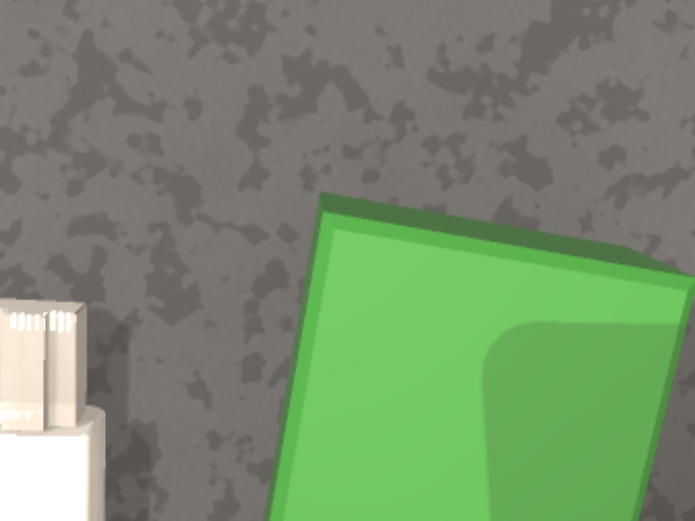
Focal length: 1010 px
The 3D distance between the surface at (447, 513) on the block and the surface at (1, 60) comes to 3.1 inches.
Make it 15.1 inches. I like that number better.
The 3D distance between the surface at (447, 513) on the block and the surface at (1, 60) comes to 3.1 inches.
